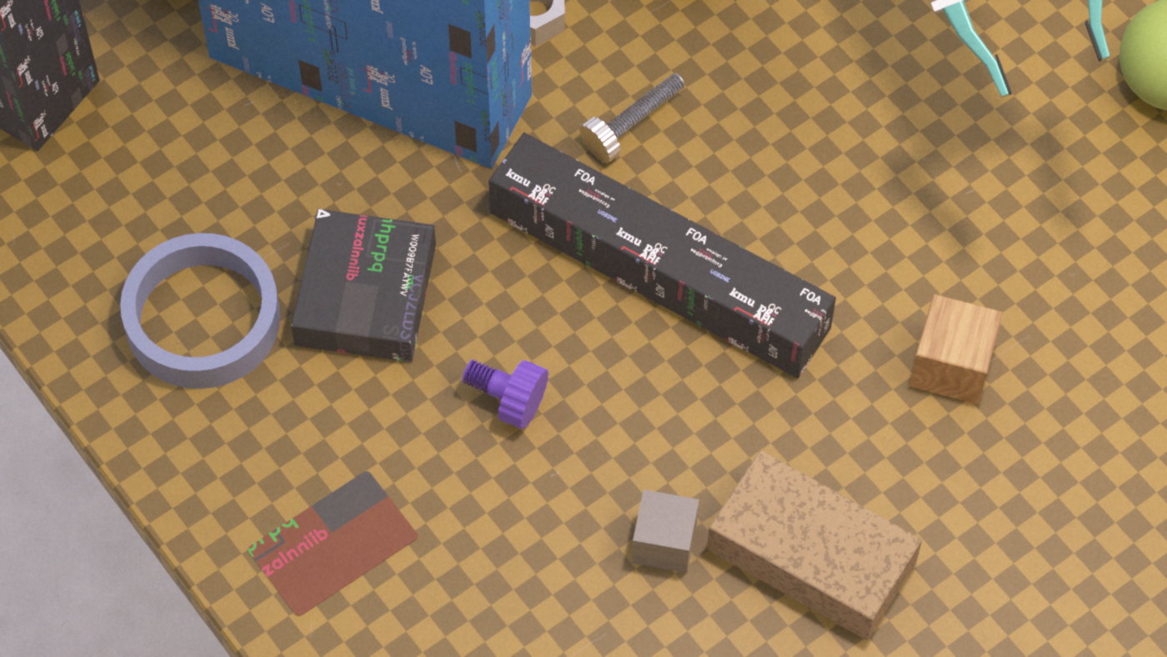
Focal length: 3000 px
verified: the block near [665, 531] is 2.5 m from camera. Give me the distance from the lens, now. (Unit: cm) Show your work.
Distance ≈ 250.0 cm, as given
No estimate is needed, so the answer is 250.0 cm.
